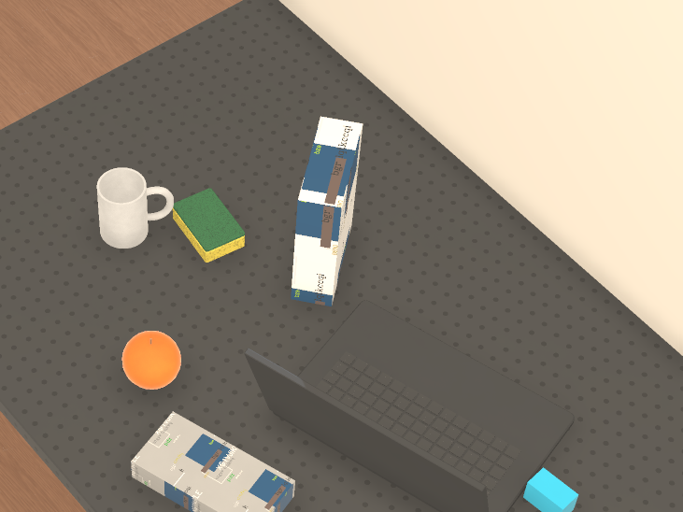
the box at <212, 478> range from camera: 2.11 m
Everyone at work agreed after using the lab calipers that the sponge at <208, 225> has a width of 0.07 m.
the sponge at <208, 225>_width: 0.07 m
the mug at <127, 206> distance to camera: 2.32 m
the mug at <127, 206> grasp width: 0.09 m
